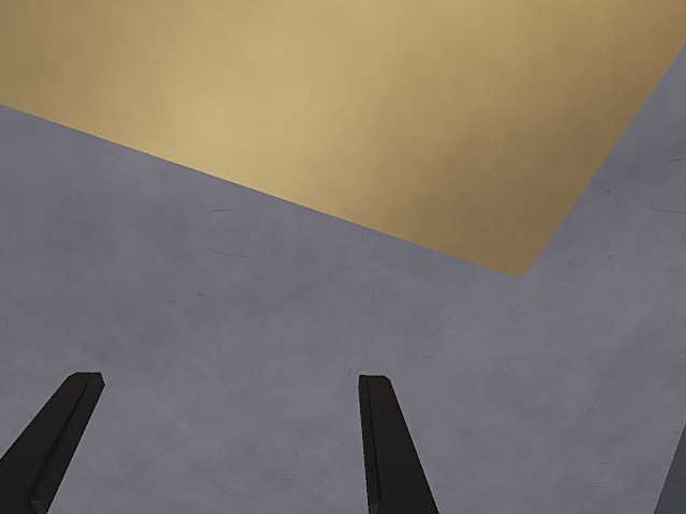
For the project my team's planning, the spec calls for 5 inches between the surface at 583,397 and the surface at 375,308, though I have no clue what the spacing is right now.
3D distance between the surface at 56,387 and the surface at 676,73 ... 27 inches.
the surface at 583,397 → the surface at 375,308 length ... 11 inches.
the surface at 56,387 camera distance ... 22 inches.
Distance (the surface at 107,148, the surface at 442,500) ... 24 inches.
